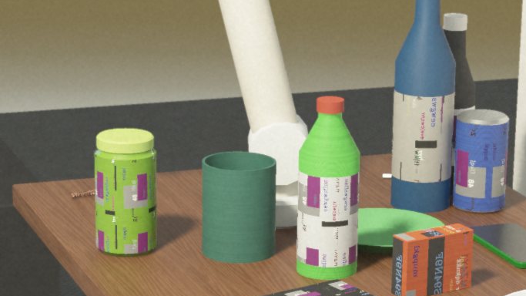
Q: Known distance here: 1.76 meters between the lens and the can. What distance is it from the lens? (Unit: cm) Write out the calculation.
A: Distance from the camera = 176.0 cm (given)
No estimate is needed, so the answer is 176.0 cm.
